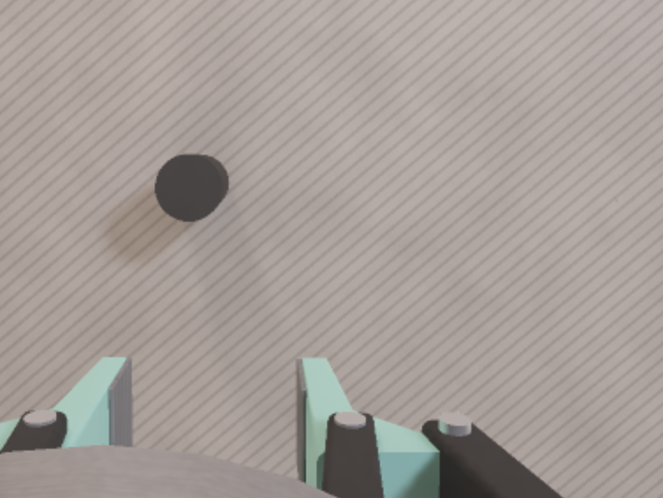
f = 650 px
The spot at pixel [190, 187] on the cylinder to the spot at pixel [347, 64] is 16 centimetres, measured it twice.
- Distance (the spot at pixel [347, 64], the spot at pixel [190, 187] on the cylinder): 16 centimetres
